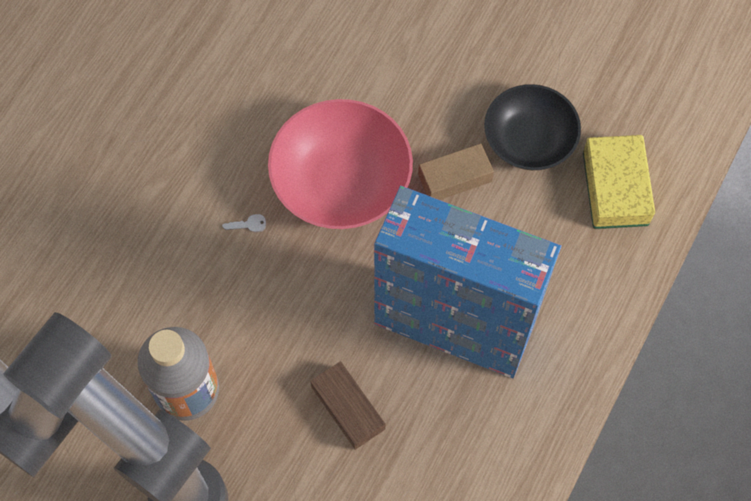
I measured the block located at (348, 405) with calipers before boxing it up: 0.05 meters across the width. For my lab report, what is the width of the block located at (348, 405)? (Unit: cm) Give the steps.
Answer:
Real size ≈ 5.0 cm (given)
There's nothing to calculate: the width is 5.0 cm.
